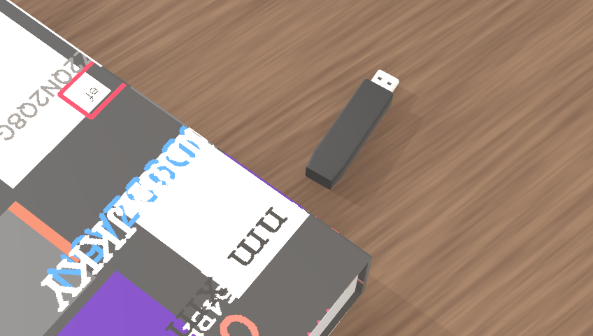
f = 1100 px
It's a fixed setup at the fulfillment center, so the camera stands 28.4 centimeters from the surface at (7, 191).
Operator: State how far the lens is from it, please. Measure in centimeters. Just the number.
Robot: 28.4
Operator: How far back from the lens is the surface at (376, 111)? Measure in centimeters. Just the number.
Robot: 31.9
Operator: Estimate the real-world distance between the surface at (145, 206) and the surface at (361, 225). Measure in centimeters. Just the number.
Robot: 6.4
